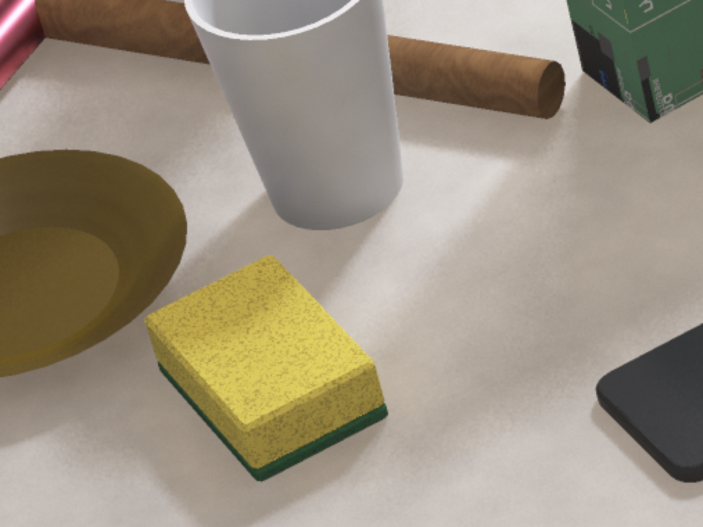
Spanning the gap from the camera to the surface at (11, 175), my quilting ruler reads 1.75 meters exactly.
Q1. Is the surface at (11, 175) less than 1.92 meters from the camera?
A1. Yes.

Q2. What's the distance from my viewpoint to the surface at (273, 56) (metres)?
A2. 1.65 meters.

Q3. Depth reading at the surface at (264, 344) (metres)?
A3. 1.62 meters.

